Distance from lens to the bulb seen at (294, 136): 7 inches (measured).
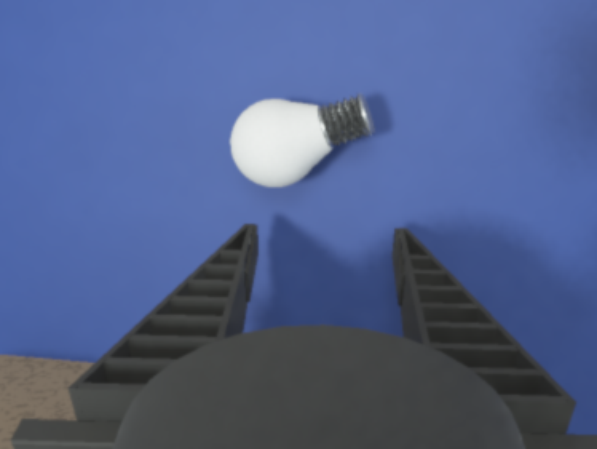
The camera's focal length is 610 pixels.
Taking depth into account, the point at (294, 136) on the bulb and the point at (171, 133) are 2.2 inches apart.
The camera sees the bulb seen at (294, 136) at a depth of 7 inches.
